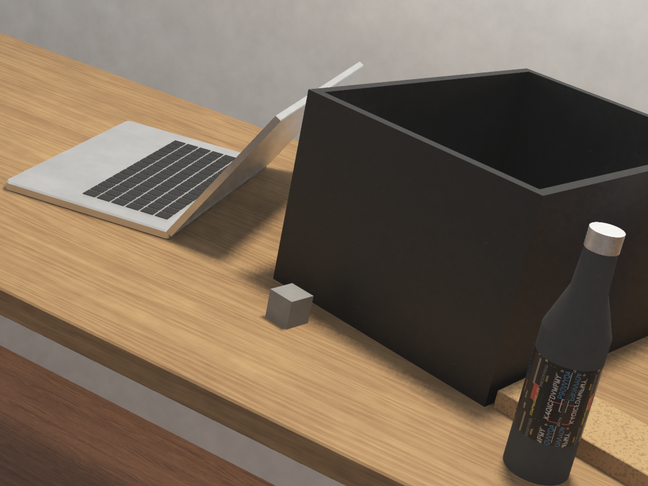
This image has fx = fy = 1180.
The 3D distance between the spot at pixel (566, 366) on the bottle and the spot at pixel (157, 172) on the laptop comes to 0.7 metres.
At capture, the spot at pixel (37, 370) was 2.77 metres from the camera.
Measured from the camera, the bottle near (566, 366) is 1.01 metres away.
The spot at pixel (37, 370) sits 2.77 metres from the camera.
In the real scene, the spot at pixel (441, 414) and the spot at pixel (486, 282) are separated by 0.14 metres, point to point.
